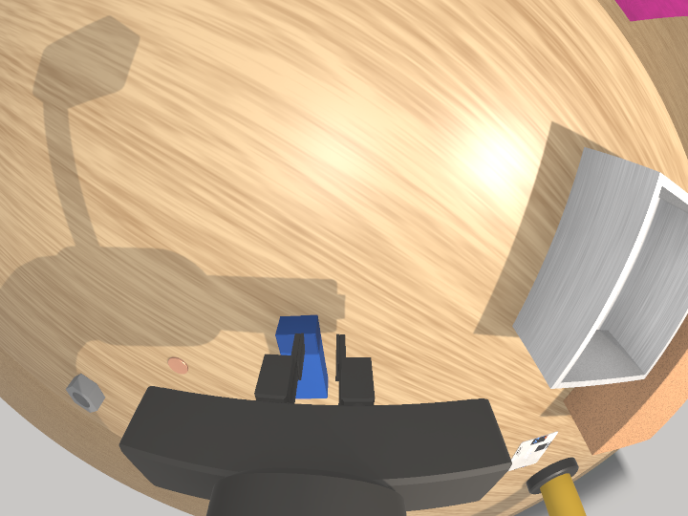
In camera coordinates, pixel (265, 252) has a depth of 18 cm.
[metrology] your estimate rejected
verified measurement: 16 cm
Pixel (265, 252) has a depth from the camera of 16 cm.
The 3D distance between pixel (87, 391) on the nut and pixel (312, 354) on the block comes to 24 cm.
